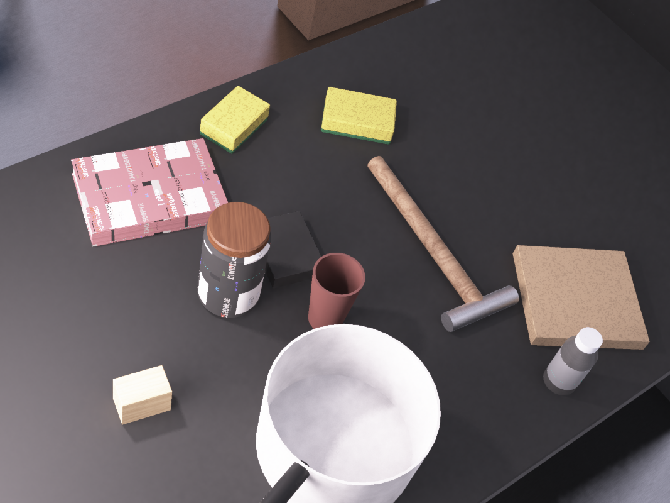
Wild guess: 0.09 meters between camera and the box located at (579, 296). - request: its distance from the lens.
1.39 meters

